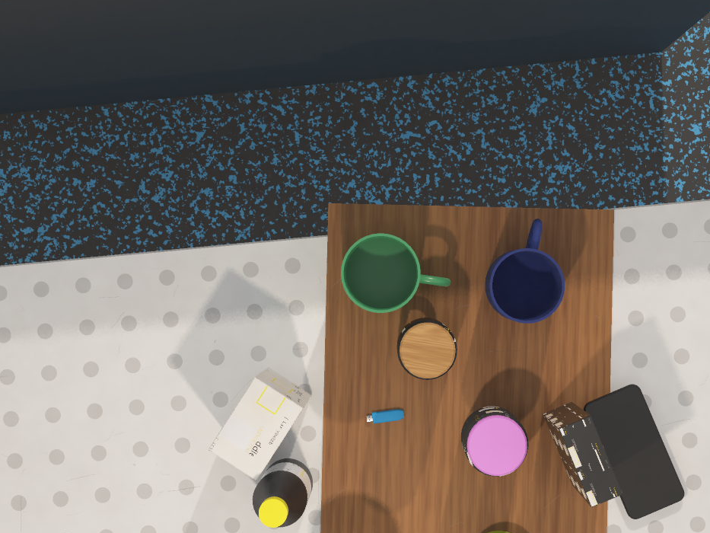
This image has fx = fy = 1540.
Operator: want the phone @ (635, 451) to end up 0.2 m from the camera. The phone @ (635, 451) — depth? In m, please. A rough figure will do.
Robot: about 1.8 m
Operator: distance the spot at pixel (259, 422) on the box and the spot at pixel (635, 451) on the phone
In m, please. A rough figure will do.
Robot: about 0.5 m
